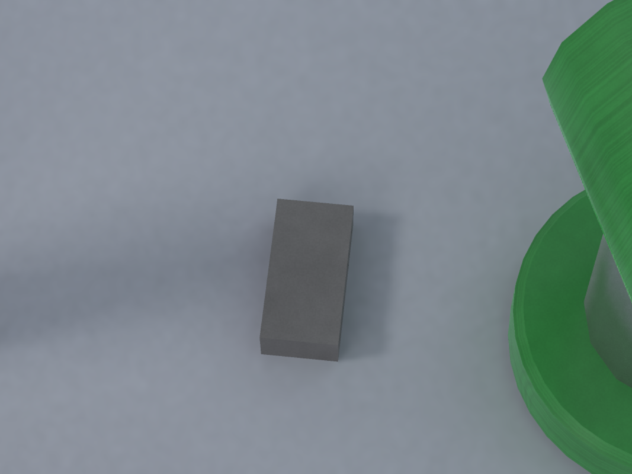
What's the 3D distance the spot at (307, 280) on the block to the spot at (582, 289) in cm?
11.8
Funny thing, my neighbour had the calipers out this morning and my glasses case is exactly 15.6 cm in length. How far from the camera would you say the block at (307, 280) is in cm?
87.2
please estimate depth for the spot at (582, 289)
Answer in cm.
85.2
